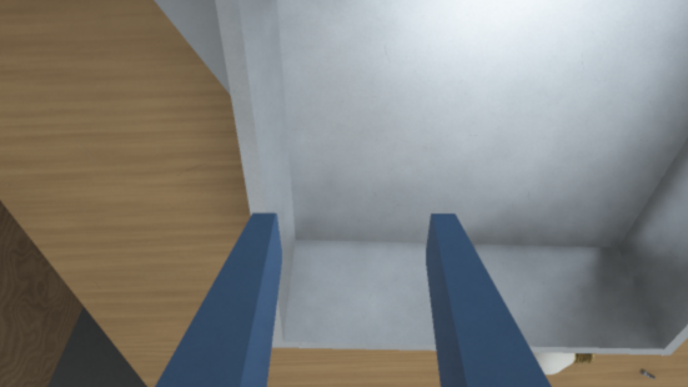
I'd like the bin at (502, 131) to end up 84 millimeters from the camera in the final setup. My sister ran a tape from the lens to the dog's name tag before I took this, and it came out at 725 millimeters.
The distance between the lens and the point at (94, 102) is 230 millimeters.
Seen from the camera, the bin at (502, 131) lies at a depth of 229 millimeters.
